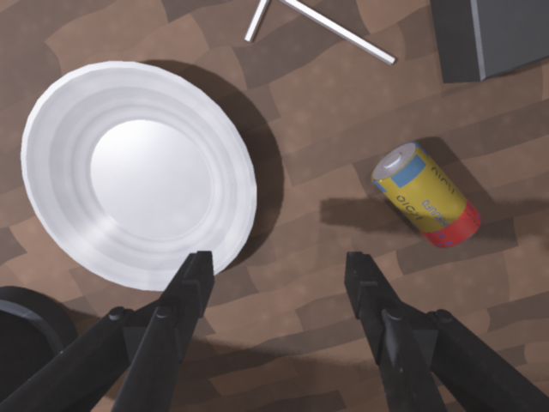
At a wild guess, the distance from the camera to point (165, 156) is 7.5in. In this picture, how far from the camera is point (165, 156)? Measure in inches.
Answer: The depth is 8in.
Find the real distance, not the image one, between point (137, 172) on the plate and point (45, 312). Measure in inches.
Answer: Estimated: 5.7in.
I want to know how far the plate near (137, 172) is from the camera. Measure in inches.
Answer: Estimated at 8.2in.
